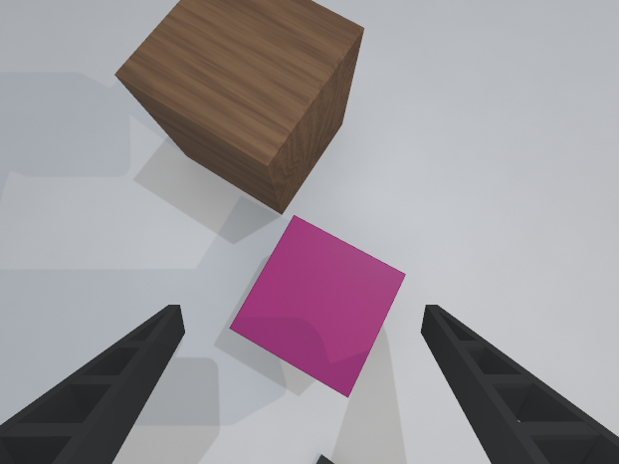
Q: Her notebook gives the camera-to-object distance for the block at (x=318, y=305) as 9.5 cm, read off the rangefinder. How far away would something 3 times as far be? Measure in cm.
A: 28.5 cm
